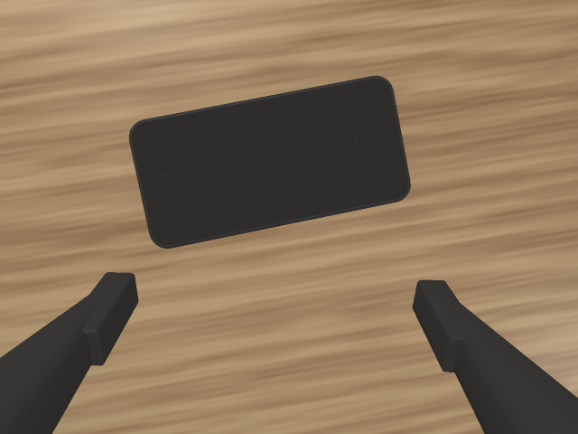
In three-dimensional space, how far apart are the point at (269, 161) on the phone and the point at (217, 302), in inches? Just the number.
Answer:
3.6
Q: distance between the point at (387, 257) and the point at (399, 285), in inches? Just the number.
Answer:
0.8
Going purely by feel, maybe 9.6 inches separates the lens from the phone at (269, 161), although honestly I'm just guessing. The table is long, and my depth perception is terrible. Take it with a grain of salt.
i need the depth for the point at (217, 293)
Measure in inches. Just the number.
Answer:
9.5
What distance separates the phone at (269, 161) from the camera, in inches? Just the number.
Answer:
9.1
